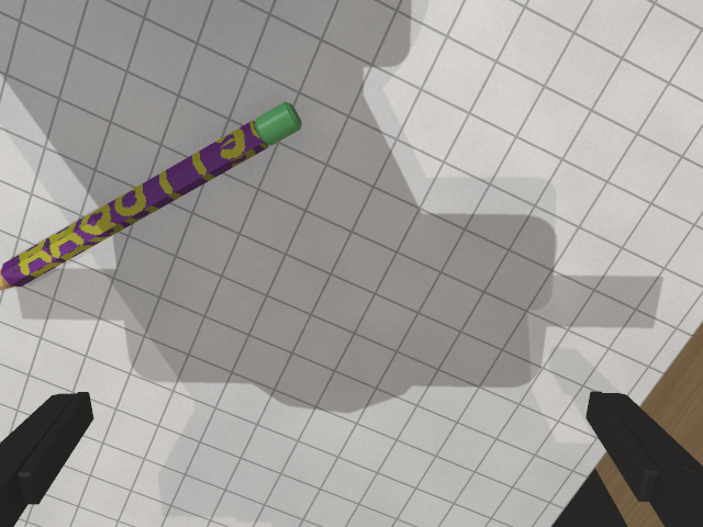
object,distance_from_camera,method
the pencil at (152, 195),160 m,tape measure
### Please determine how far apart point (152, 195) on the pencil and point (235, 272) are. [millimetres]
Roughly 32 millimetres in a straight line.

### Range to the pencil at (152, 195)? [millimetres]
About 160 millimetres, going by the photo. Is 160 m a typo?

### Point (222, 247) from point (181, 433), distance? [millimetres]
Looks like 66 millimetres.

